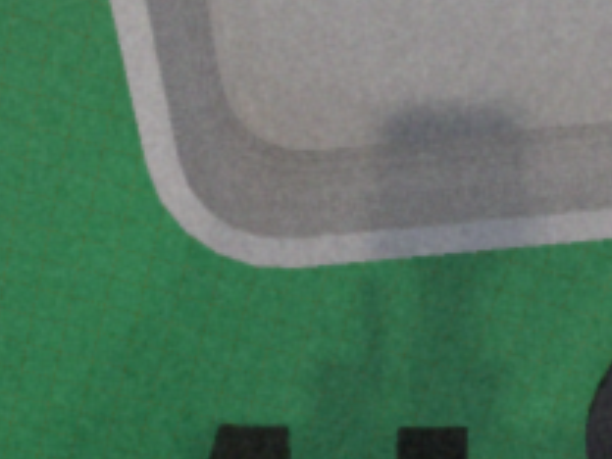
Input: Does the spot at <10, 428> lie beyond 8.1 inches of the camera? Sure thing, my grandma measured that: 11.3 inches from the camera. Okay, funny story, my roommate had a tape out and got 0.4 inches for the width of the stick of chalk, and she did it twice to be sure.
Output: Yes.
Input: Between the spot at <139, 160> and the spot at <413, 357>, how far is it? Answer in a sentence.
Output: The vector from the spot at <413, 357> to the spot at <139, 160> has a length of 3.4 inches.
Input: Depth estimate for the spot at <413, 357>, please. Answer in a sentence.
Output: The distance between the lens and the spot at <413, 357> is 10.5 inches.
